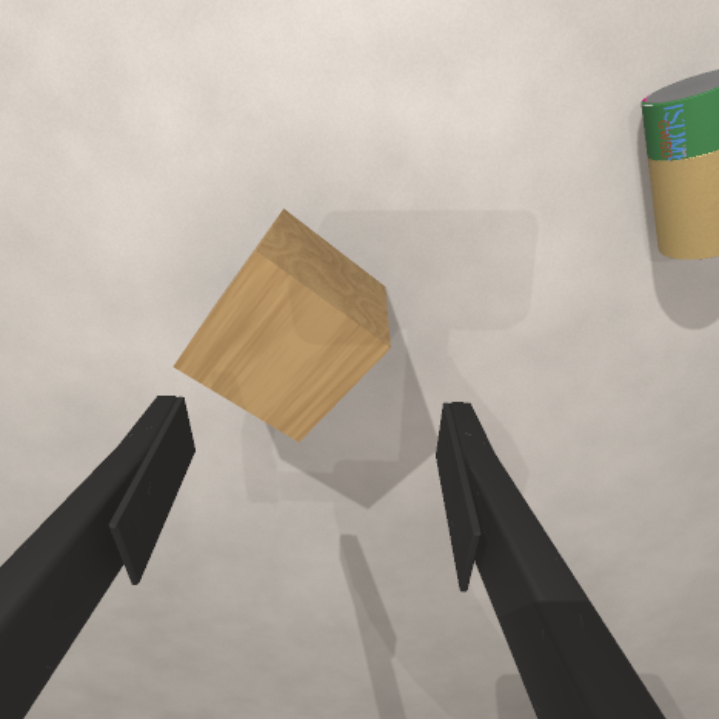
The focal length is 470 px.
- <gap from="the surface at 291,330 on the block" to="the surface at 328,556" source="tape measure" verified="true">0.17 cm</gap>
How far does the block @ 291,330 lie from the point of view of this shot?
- About 0.138 metres.
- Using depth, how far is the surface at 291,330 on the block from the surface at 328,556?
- Roughly 0.174 metres. The 0.17 cm figure must have the wrong number or unit.
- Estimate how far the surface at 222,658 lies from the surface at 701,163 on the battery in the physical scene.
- About 0.37 metres.
